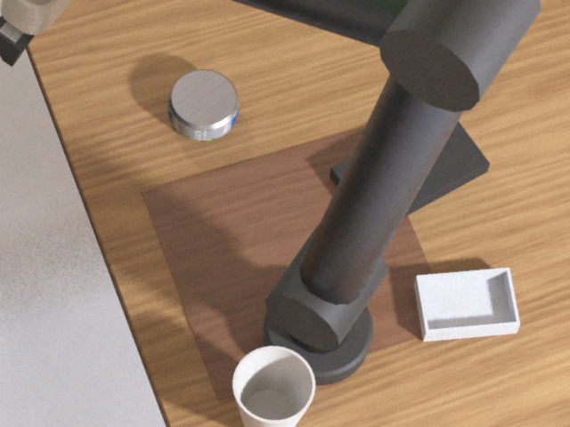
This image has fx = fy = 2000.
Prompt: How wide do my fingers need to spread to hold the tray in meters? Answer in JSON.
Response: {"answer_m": 0.08}

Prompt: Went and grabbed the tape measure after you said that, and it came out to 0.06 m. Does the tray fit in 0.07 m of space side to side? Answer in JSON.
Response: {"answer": true}

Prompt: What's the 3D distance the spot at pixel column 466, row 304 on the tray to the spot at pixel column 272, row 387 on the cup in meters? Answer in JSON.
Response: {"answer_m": 0.19}

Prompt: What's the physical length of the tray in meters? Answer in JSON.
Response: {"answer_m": 0.09}

